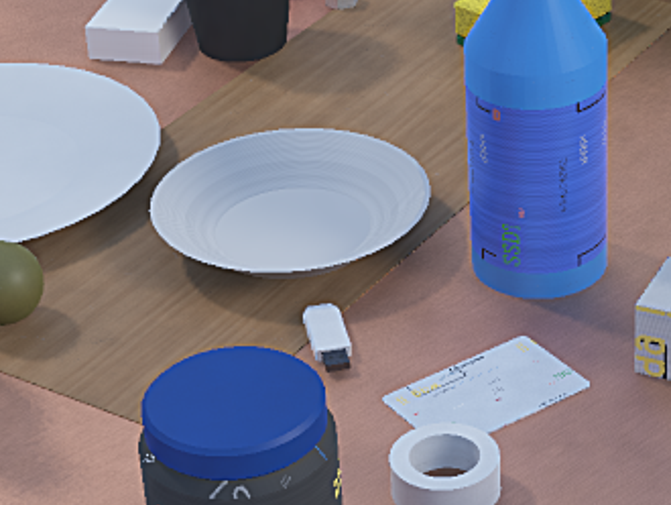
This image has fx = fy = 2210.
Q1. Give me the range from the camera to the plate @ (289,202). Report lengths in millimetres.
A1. 1206 mm

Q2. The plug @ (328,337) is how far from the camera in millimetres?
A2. 1087 mm

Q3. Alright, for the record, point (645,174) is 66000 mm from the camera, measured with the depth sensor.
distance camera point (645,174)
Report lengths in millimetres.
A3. 66000 mm can't be right. It looks like about 1216 mm.

